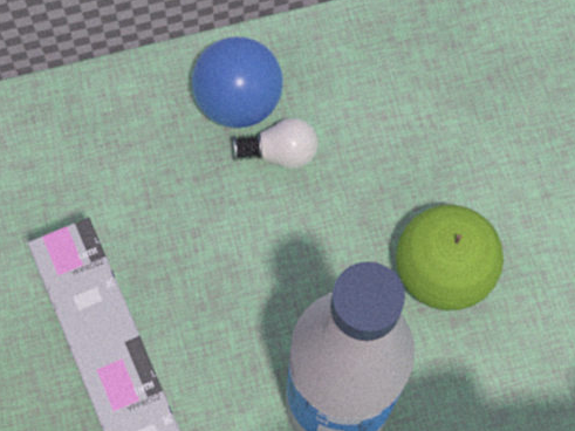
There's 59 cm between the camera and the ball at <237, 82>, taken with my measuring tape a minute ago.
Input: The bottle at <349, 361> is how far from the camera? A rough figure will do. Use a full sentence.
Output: The bottle at <349, 361> sits 45 cm from the camera.
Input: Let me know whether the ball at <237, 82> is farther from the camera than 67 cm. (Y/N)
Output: N
